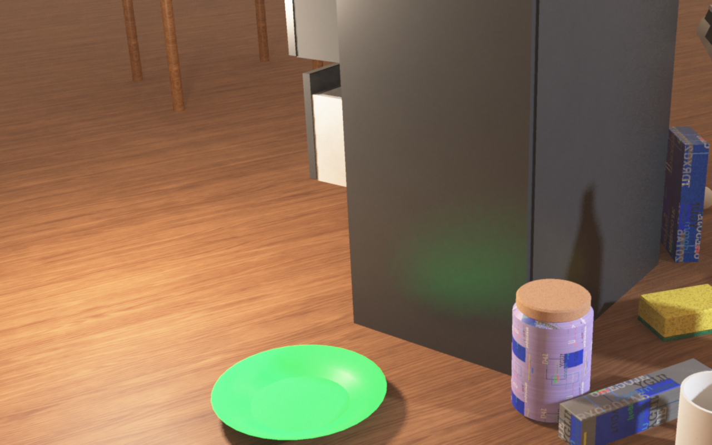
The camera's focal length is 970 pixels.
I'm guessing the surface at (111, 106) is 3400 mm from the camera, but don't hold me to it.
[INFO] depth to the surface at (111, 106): 2447 mm
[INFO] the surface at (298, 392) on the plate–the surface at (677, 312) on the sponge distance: 489 mm
